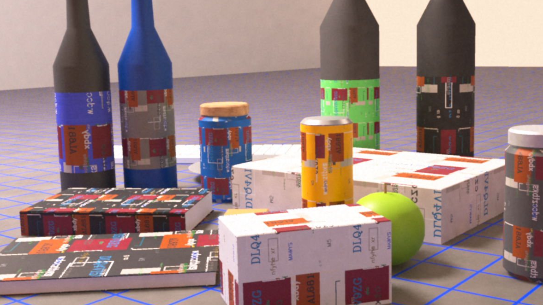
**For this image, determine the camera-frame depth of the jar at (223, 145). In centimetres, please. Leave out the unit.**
97

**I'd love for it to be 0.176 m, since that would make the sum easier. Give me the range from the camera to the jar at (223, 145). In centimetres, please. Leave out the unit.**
97

